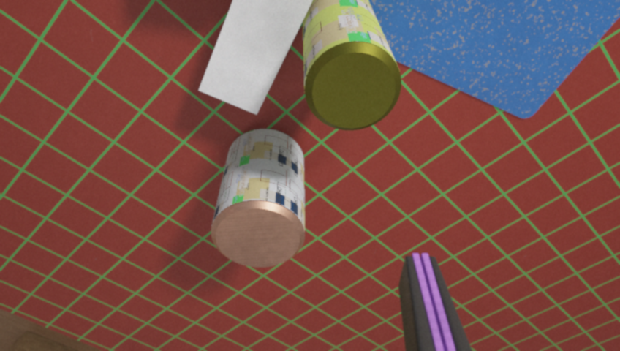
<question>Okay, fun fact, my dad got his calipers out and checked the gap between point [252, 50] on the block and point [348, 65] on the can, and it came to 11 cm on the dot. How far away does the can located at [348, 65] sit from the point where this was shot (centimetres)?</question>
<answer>It's 22.7 centimetres away.</answer>
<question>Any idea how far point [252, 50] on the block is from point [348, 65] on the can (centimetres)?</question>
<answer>Straight line: 11 centimetres.</answer>
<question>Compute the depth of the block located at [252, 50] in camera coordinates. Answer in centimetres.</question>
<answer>The camera is 31.2 centimetres from the block located at [252, 50].</answer>
